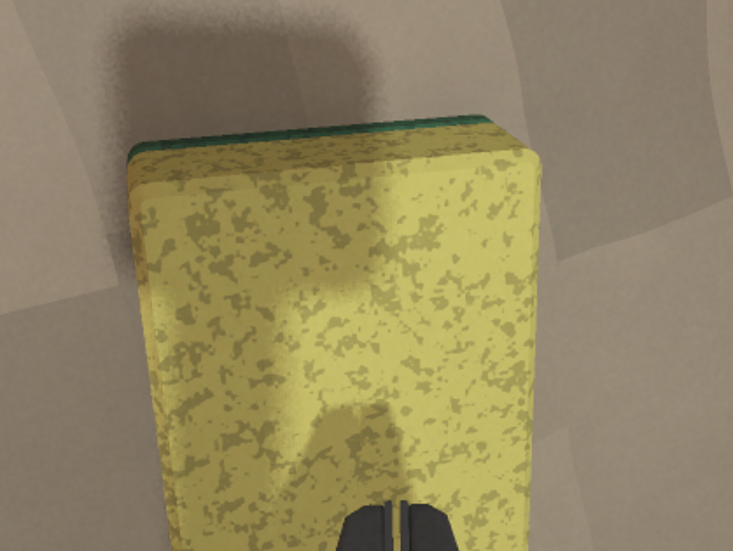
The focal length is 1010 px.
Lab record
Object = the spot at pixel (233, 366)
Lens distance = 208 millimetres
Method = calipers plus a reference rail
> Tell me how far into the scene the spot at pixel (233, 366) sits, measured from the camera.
208 millimetres
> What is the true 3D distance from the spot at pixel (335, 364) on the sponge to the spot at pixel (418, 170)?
45 millimetres
